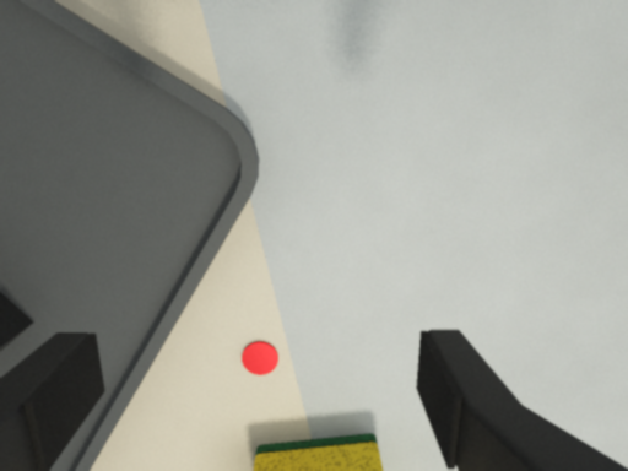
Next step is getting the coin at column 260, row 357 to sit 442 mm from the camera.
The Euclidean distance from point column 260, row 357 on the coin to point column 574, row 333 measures 166 mm.
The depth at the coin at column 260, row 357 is 229 mm.
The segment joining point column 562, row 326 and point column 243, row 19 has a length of 219 mm.
